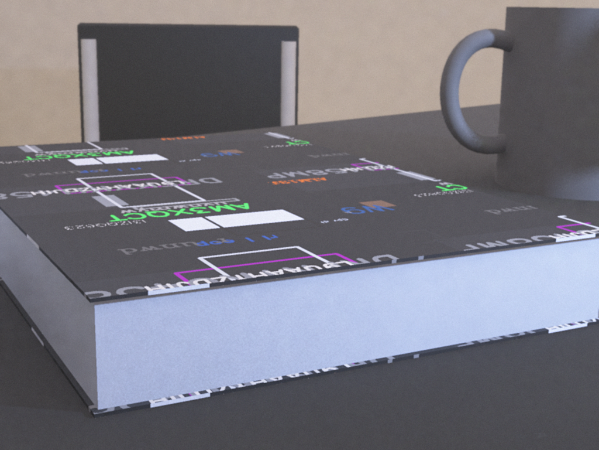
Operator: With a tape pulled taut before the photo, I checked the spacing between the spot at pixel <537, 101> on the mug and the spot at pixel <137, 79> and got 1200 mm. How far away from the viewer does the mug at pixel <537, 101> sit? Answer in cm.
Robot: 41 cm.
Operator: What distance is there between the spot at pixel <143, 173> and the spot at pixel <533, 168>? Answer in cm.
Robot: 18.6 cm.
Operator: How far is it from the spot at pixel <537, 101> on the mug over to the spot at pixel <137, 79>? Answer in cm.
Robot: 120 cm.
